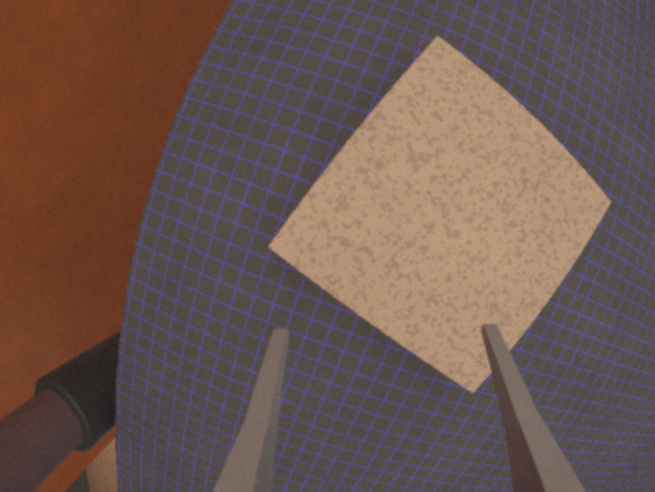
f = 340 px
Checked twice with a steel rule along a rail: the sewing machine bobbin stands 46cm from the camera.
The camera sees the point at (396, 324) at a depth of 19.3cm.
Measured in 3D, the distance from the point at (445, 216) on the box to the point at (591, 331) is 17.6cm.
